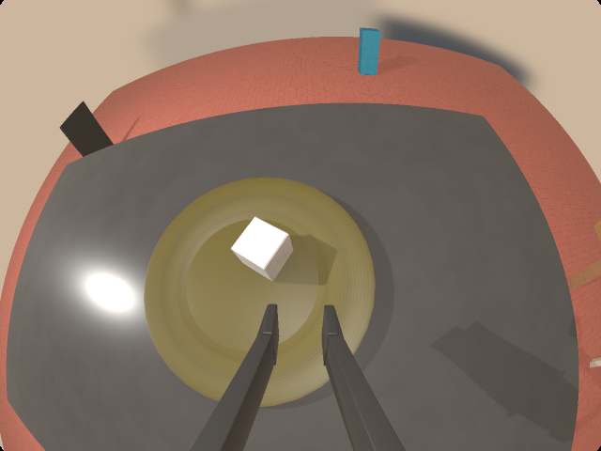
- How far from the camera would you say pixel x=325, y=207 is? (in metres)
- about 0.263 m
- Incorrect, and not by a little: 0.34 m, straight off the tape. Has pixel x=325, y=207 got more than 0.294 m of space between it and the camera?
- yes
